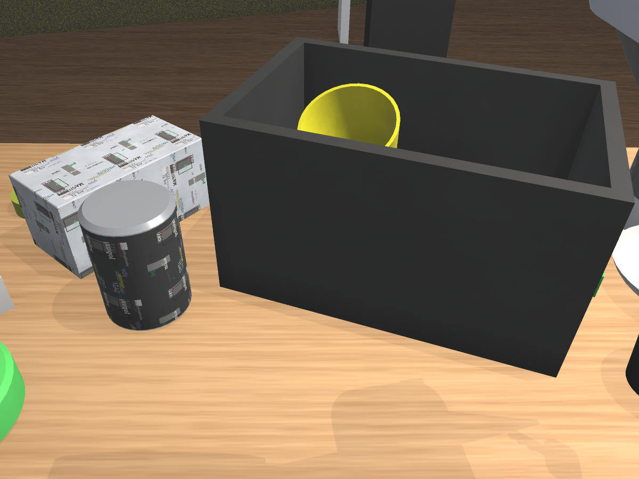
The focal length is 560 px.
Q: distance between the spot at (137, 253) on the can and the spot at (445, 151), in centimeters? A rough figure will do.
32 centimeters

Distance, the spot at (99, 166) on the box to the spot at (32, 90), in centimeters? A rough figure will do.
209 centimeters

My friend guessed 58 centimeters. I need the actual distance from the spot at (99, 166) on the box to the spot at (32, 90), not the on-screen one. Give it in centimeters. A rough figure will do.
209 centimeters

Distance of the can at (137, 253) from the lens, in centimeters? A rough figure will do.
42 centimeters

